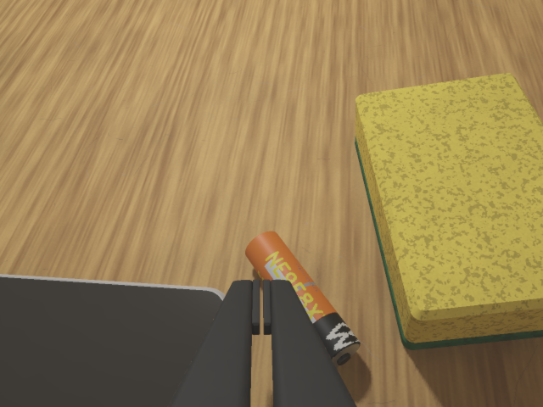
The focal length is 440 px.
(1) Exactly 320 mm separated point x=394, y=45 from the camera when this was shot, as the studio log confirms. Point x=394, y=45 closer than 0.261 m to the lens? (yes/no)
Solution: No
